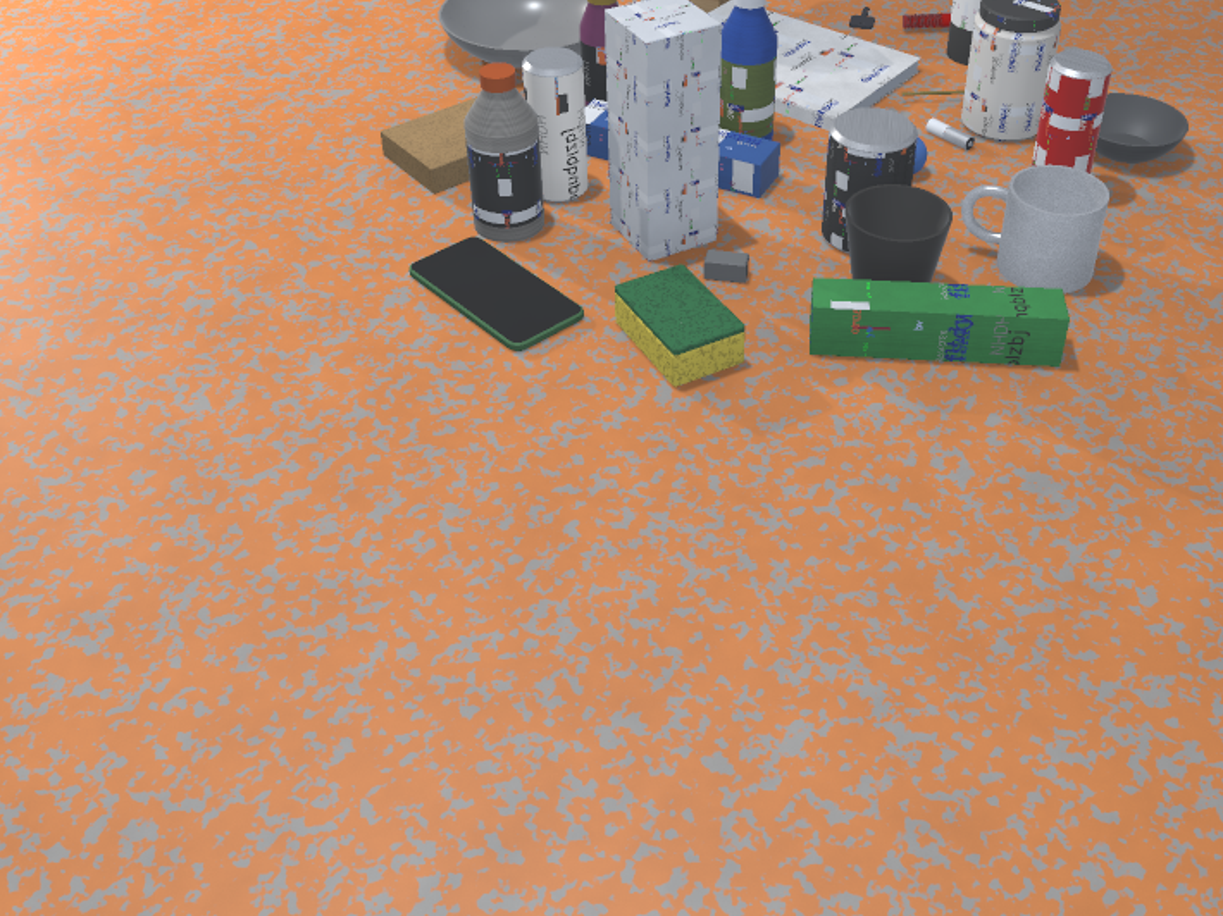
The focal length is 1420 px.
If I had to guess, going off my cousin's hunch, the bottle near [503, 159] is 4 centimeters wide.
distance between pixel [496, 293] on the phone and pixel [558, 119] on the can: 18 centimeters
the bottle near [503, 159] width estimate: 6 centimeters
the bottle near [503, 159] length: 16 centimeters
